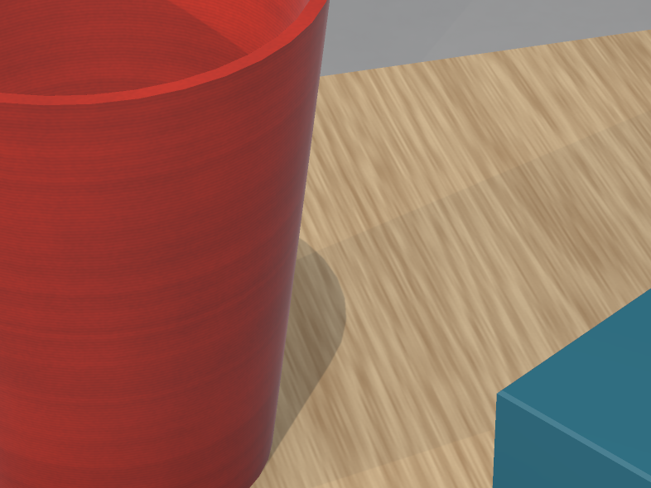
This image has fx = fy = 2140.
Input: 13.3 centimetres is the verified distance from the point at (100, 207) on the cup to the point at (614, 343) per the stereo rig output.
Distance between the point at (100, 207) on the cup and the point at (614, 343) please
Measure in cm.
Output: 13.3 centimeters.
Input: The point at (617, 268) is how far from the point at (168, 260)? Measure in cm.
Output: ~20.9 centimeters.
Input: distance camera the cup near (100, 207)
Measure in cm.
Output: ~49.7 centimeters.
